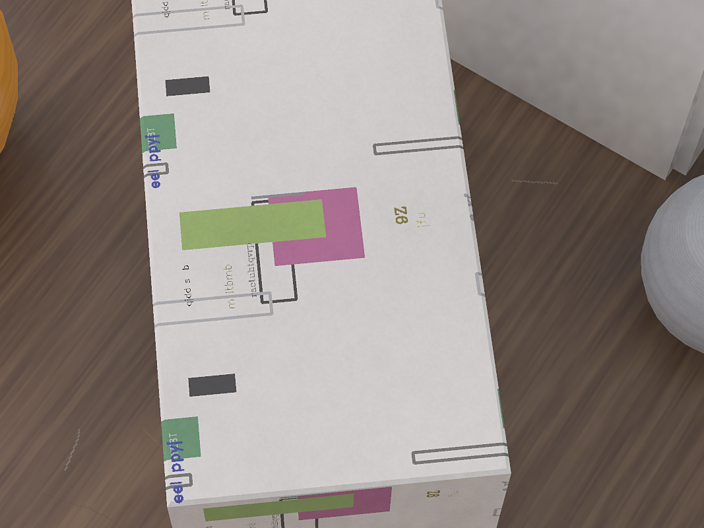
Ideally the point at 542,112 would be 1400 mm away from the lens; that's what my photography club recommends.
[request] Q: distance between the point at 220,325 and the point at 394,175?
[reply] 47 mm
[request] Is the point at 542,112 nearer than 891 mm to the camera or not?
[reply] Yes
